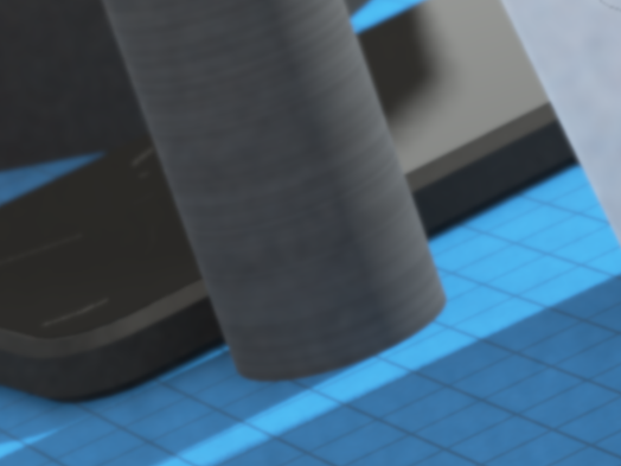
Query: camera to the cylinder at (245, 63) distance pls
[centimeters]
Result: 47.4 cm.
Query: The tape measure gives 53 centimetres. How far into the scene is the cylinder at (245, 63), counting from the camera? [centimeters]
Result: 53 cm.
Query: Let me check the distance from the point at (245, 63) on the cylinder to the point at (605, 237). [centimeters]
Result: 5.5 cm.
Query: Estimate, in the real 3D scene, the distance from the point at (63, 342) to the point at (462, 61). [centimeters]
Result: 9 cm.
